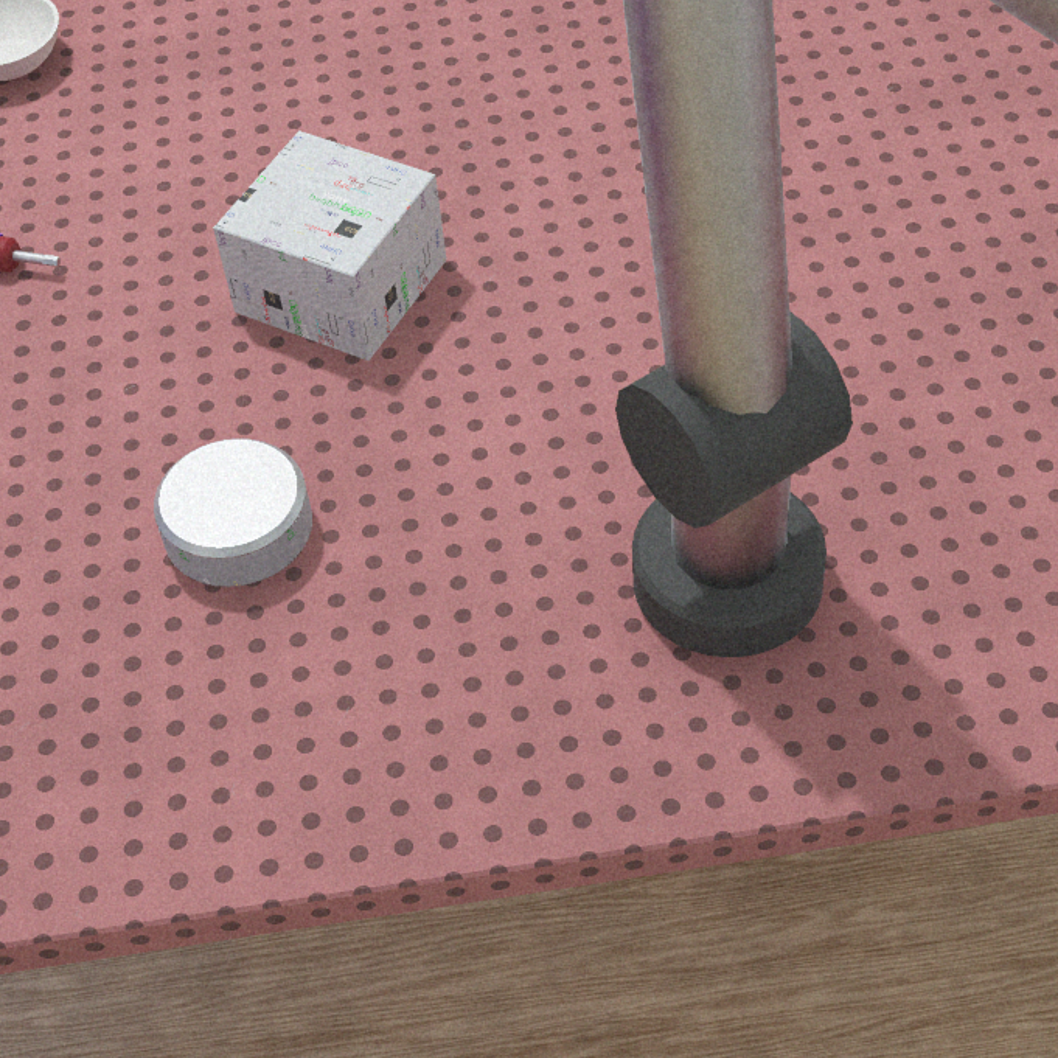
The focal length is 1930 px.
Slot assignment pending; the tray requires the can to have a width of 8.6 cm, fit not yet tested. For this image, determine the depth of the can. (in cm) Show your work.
Physical span ≈ 8.2 cm
Edge pixels: (160, 531), (306, 494)
Span in pixels = √((306 - 160)² + (531 - 494)²) = 151 px
Distance = focal length × physical span / span in pixels = 1930 × 8.2 / 151 = 104.8 cm
